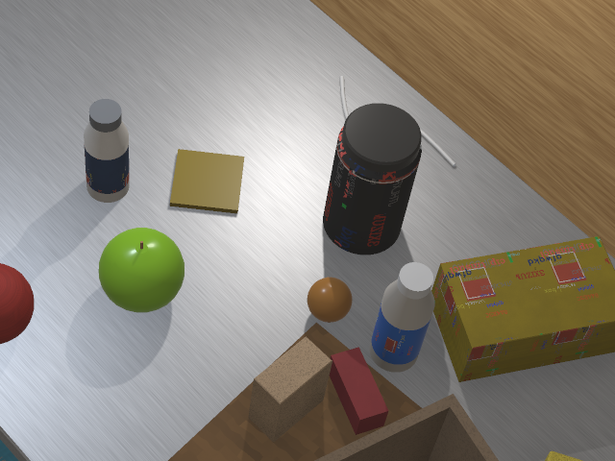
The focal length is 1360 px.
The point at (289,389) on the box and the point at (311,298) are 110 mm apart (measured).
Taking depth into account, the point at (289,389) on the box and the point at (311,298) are 110 mm apart.
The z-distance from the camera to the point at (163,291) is 1047 mm.
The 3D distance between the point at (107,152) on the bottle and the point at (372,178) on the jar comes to 214 mm.
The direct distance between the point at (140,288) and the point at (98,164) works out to 121 mm.
